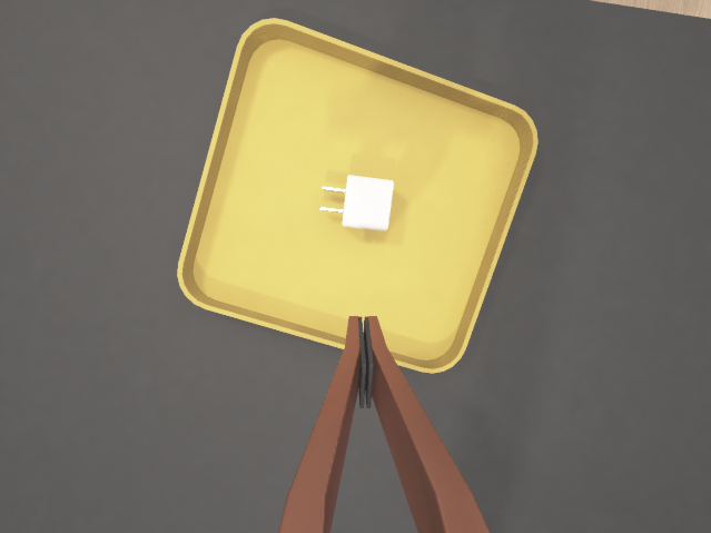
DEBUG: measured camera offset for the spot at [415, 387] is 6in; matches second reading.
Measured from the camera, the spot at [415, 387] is 6in away.
